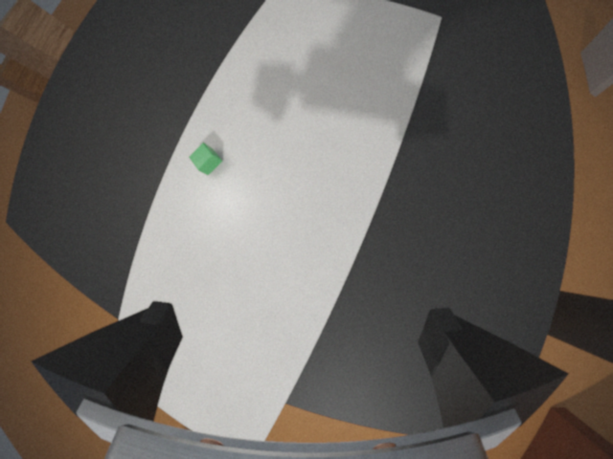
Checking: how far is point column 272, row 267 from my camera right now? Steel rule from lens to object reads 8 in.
8 in
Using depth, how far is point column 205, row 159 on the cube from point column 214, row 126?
1.6 in
